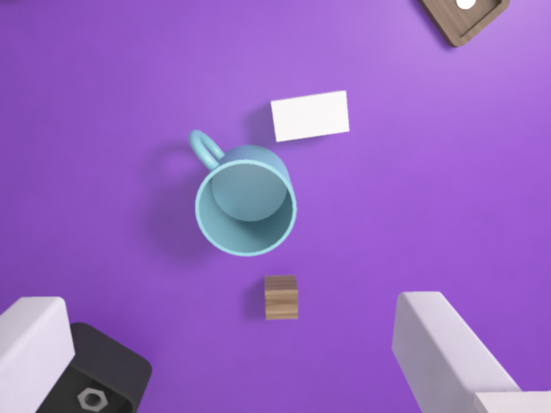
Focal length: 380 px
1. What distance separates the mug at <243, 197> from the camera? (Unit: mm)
~413 mm
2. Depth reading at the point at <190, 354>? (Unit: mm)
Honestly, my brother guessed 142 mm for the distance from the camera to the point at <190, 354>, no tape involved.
~475 mm
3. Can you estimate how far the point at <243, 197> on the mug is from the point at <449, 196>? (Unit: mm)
~228 mm
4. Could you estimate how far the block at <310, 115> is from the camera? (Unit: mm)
~357 mm
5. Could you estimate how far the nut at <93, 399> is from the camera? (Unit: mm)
~478 mm
